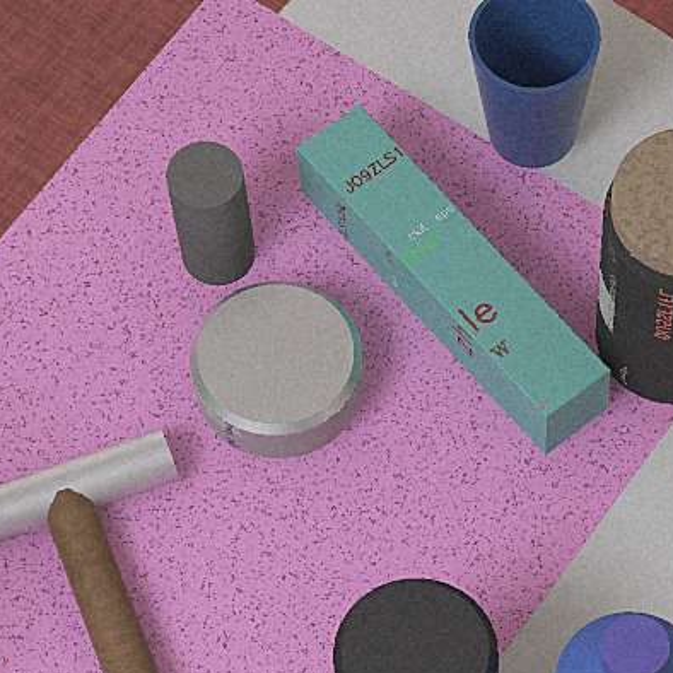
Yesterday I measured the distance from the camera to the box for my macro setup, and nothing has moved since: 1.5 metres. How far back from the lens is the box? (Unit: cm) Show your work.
Depth ≈ 150.0 cm, as given
There's nothing to calculate: the depth is 150.0 cm.
